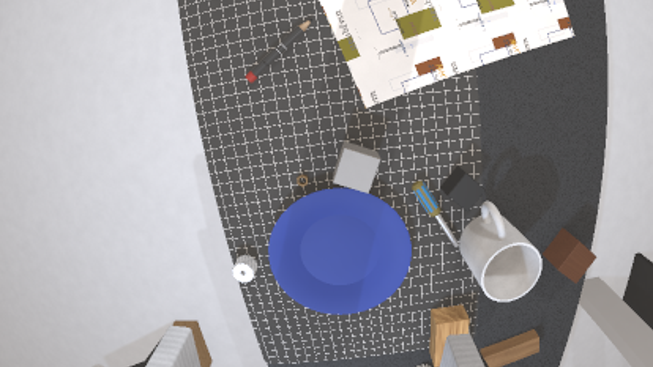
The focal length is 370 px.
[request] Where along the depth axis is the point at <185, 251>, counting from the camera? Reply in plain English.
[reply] About 1510 mm from the camera.
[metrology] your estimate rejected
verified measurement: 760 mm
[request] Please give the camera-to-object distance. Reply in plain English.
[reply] The depth is 760 mm.
